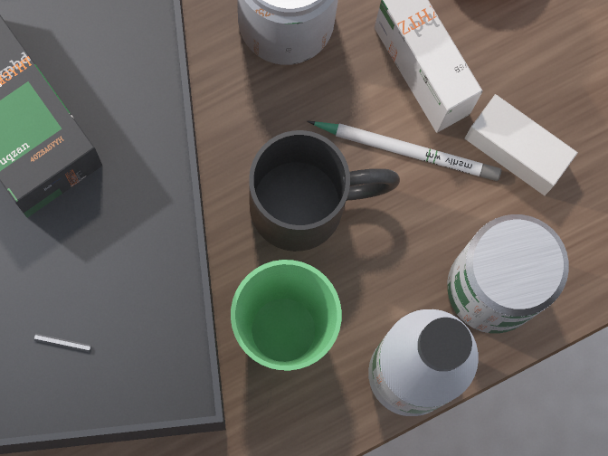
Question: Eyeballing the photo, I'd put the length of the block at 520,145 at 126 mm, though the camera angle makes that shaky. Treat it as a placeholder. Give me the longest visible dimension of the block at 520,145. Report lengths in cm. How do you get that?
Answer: Distance ≈ 124.0 cm
Edge pixels: (479, 116), (561, 174)
Size in the image = √((561 − 479)² + (174 − 116)²) = 100 px
Focal length ≈ 1790 px
True size = distance × size in the image ÷ focal length = 124.0 × 100 ÷ 1790 = 6.9 cm
